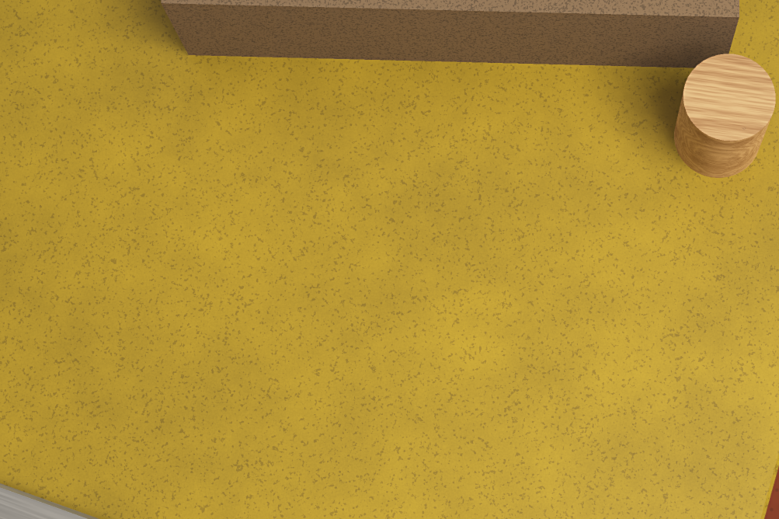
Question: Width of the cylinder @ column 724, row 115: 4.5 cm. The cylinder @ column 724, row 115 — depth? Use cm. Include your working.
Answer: Actual size: about 4.5 cm (from the question)
Edges: (680, 105), (766, 126)
Apparent size = sqrt((766 - 680)^2 + (126 - 105)^2) = 89 px
Focal length: about 1770 px
Distance = focal length * actual size / apparent size = 1770 * 4.5 / 89 = 89.5 cm
